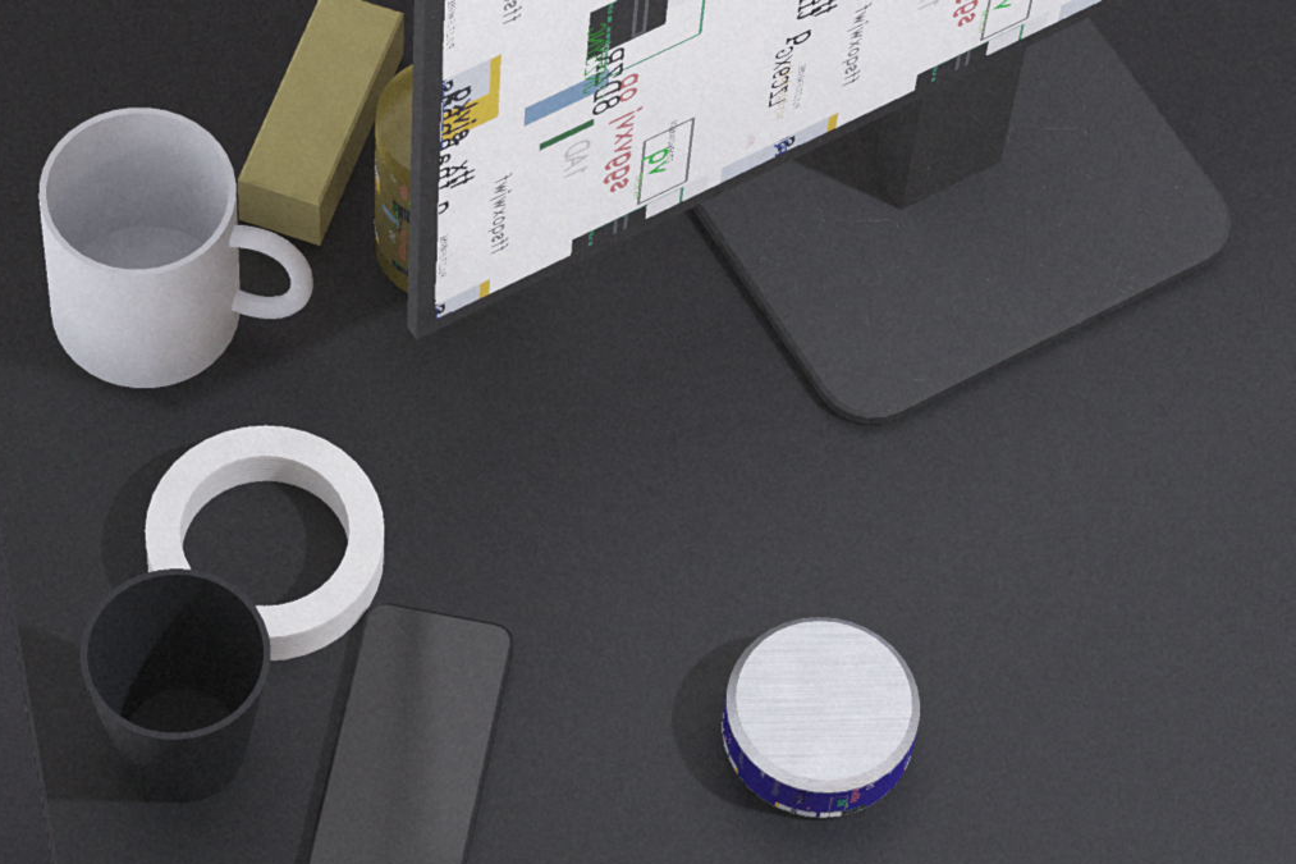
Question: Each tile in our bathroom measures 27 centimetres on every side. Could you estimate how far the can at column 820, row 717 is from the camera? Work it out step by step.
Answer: True span ~ 8.4 cm
Endpoints: (725, 696), (914, 738)
Span in the image = sqrt((914 - 725)**2 + (738 - 696)**2) = 194 px
Focal length ~ 4870 px
Distance from the camera = focal length * true span / span in the image = 4870 * 8.4 / 194 = 210.9 cm
